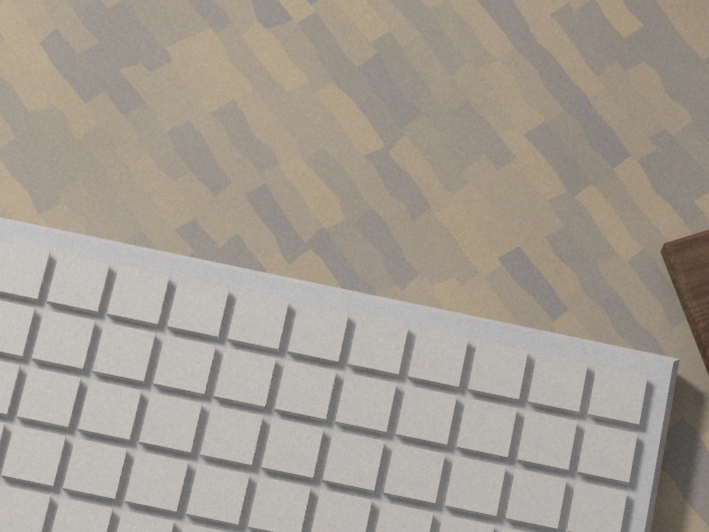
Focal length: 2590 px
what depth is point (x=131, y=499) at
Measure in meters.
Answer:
about 0.784 m
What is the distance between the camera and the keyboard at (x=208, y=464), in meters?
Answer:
about 0.792 m
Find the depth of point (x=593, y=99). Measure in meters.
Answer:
about 0.855 m
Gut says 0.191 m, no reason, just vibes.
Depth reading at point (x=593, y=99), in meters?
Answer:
about 0.855 m
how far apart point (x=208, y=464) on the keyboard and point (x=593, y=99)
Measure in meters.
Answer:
about 0.18 m
